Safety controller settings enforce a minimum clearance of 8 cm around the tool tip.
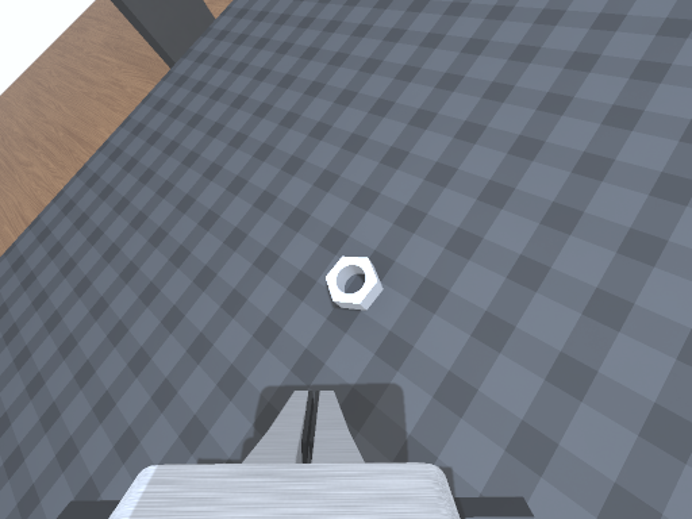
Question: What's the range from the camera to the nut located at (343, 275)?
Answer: Estimated at 19 cm.

